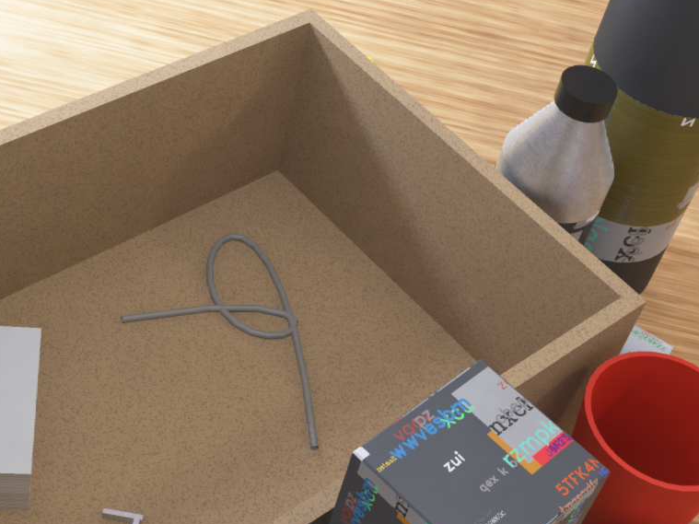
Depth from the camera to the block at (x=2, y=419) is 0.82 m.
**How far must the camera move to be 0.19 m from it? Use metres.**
0.63 m.

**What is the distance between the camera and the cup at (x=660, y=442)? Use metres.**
0.87 m.

